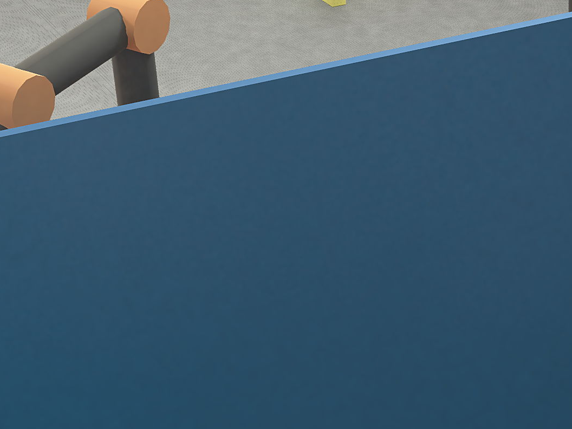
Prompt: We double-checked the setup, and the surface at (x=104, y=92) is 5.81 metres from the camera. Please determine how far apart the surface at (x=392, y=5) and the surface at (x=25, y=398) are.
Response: 4.38 metres

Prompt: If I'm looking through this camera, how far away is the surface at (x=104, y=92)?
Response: 5.81 metres

